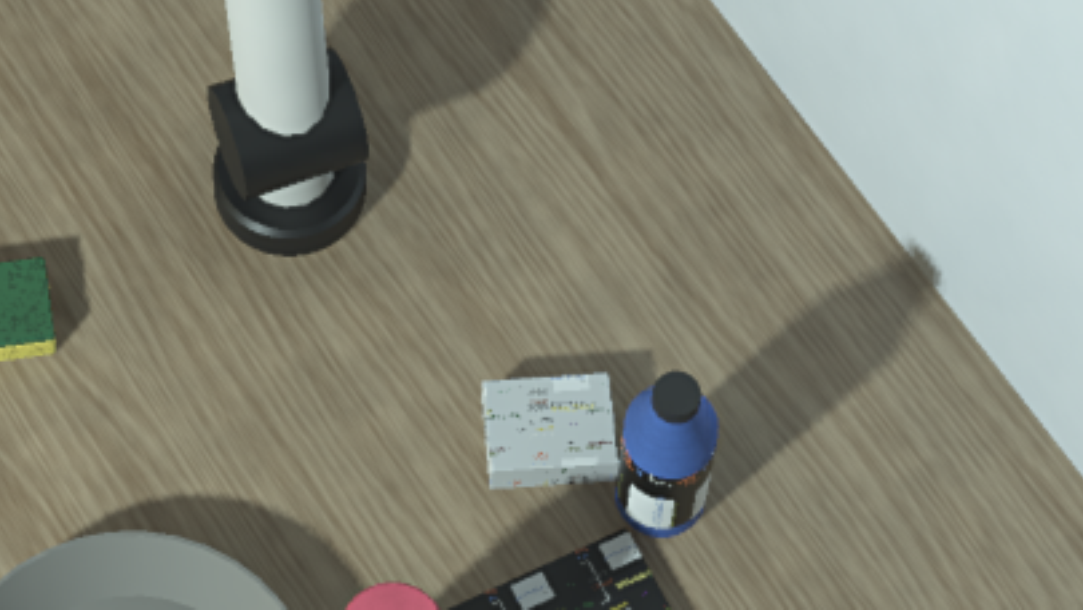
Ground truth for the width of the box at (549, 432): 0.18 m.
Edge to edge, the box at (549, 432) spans 0.18 m.
